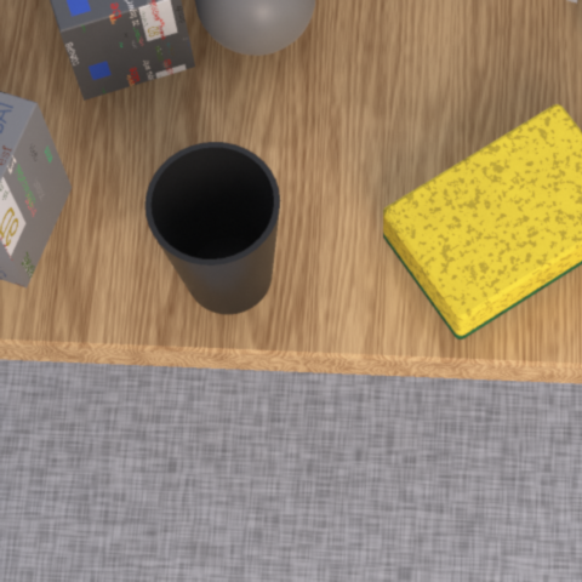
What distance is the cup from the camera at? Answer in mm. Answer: 926mm.
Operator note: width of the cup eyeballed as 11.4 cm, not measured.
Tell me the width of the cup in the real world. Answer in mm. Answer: 63mm.
